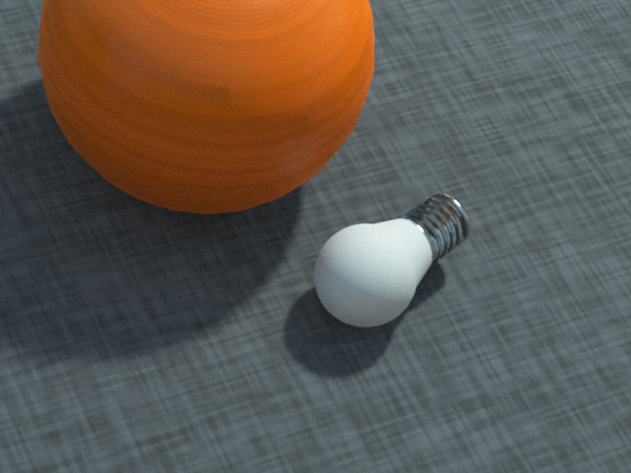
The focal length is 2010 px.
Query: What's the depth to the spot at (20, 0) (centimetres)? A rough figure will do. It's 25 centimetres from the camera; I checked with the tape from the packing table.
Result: 25 centimetres
